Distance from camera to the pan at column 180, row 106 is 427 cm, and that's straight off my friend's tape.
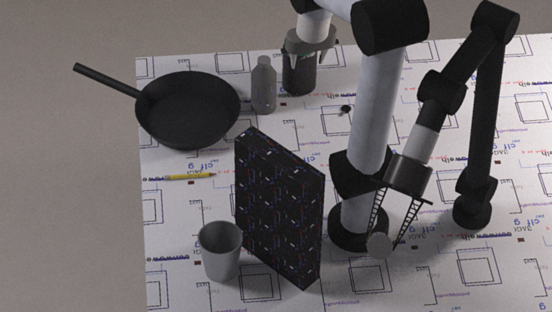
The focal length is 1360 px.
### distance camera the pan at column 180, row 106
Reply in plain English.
The depth is 427 cm.

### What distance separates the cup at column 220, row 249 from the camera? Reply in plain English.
382 cm from the camera.

